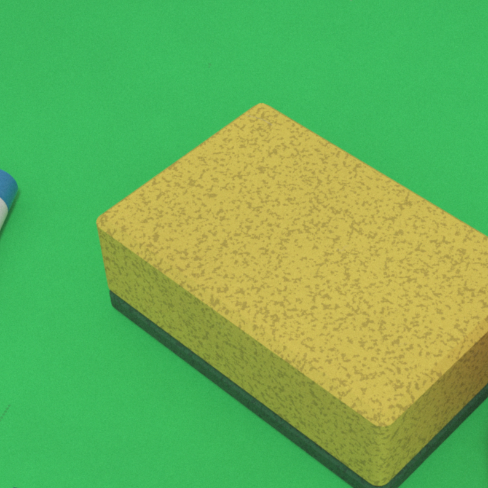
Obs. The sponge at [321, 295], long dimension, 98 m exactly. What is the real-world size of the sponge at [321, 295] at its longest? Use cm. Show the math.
98 m can't be right, so I'll go by the picture.
Distance ≈ 31.7 cm
Opposite edges: (166, 167), (480, 403)
Size in the image = √((480 − 166)² + (403 − 167)²) = 393 px
Focal length ≈ 1270 px
Real size = distance × size in the image / focal length = 31.7 × 393 / 1270 = 9.8 cm
